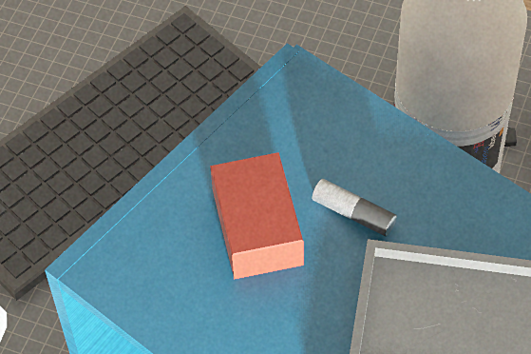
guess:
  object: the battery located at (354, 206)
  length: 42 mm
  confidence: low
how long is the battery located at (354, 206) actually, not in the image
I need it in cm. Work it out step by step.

Distance ~ 86.2 cm
Endpoints: (314, 187), (393, 226)
Size in pixels = sqrt((393 - 314)**2 + (226 - 187)**2) = 88 px
Focal length ~ 1470 px
Real size = distance * size in pixels / focal length = 86.2 * 88 / 1470 = 5.2 cm
